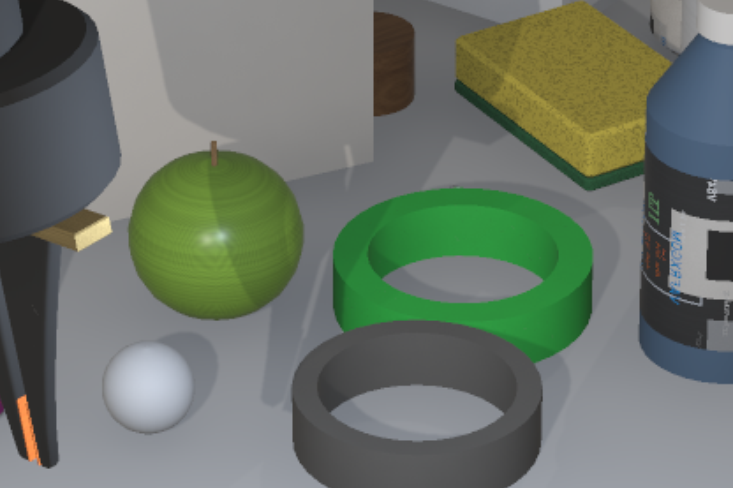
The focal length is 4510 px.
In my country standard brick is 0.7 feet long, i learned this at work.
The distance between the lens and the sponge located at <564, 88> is 6.2 feet.
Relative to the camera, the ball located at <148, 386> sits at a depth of 5.6 feet.
